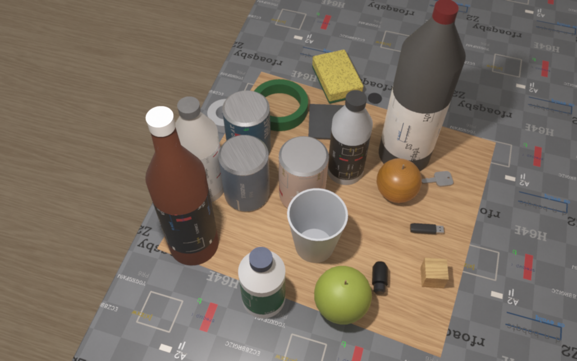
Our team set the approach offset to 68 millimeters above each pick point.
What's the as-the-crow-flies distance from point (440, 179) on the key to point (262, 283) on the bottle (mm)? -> 378 millimeters
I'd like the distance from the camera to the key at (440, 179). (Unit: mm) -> 963 millimeters
